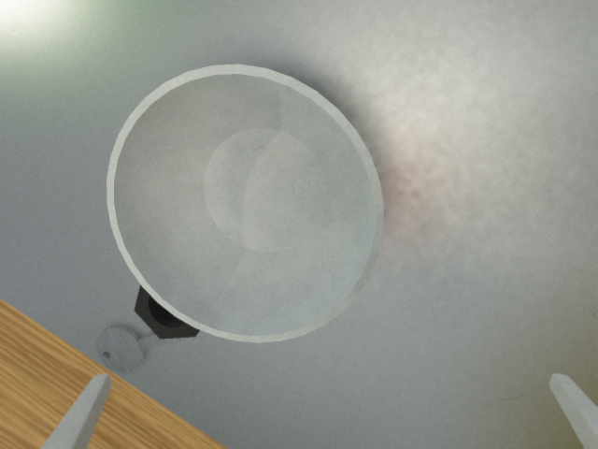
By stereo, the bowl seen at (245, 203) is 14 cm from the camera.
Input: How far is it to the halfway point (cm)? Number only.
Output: 7
